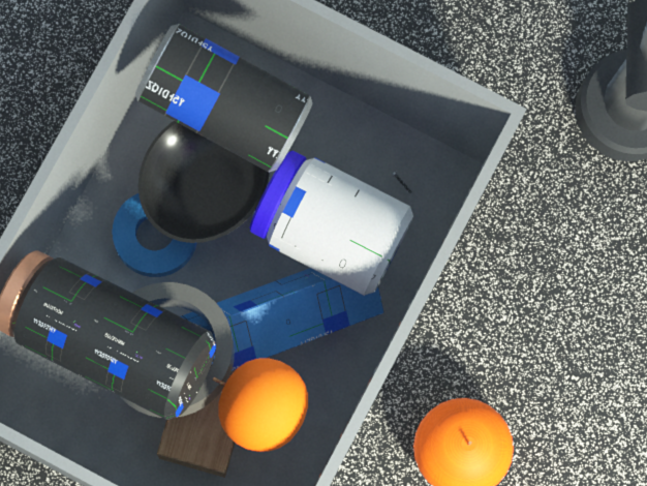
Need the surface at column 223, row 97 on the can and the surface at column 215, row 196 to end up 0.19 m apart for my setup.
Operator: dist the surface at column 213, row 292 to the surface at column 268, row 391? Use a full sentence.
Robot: Measured in 3D, the distance from the surface at column 213, row 292 to the surface at column 268, row 391 is 0.19 m.
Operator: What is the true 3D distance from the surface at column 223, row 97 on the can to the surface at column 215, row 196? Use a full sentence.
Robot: In the real scene, the surface at column 223, row 97 on the can and the surface at column 215, row 196 are separated by 0.15 m, point to point.
